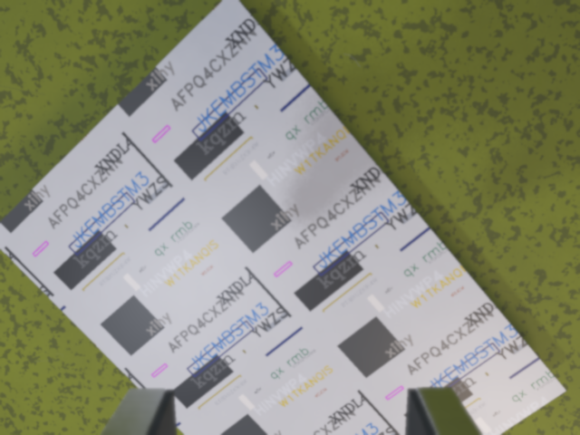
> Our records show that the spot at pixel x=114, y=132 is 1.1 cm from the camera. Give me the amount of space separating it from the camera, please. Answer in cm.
That 1.1 cm doesn't fit this picture. I'd estimate 20 cm.
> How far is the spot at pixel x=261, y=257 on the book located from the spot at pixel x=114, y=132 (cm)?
8.2 cm
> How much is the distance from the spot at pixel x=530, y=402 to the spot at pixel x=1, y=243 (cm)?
25 cm
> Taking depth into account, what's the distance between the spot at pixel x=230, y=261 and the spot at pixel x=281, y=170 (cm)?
4.6 cm
